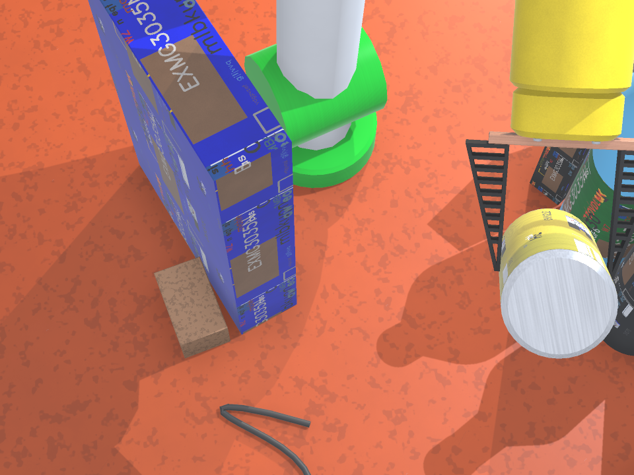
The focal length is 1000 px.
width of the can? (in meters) 0.064 m
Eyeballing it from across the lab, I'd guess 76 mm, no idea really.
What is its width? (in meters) 0.064 m
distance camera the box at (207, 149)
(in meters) 0.685 m
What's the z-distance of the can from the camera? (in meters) 0.572 m
